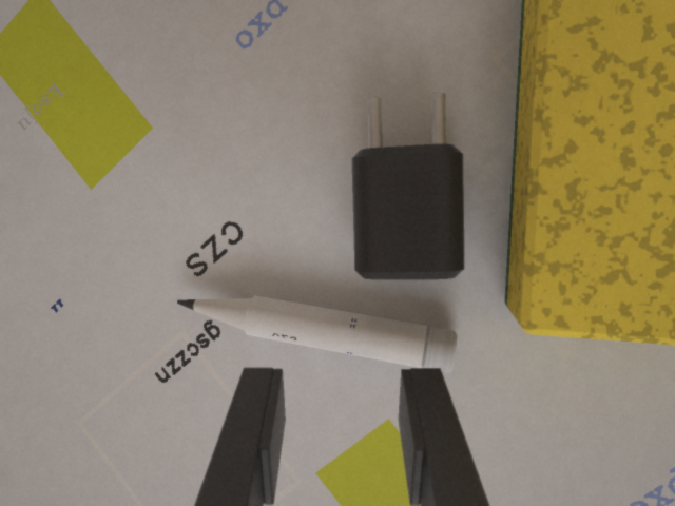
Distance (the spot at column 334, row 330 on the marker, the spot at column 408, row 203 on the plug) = 4.7 centimeters
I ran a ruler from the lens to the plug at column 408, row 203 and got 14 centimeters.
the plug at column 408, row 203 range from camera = 14 centimeters
